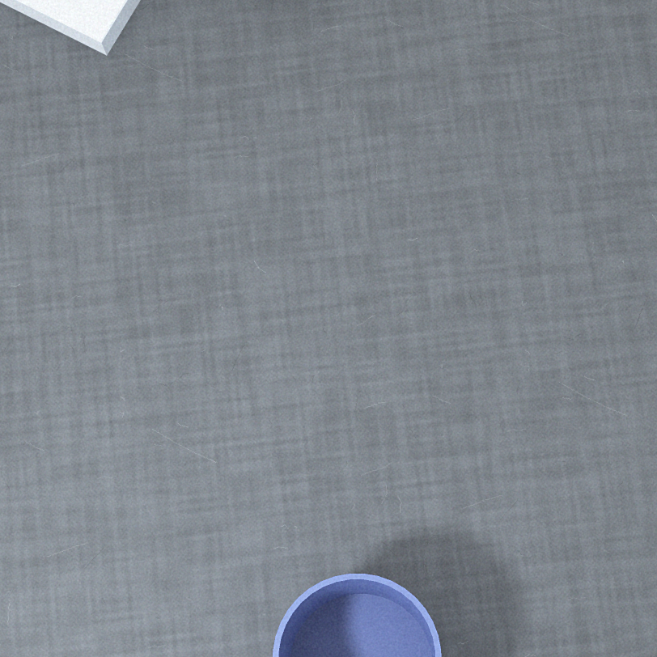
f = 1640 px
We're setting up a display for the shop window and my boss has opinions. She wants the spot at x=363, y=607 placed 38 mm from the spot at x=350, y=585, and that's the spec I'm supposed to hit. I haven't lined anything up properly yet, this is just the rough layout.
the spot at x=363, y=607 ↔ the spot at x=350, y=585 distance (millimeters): 52
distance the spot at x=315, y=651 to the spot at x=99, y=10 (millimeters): 406
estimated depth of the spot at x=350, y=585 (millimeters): 872
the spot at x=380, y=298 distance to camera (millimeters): 969
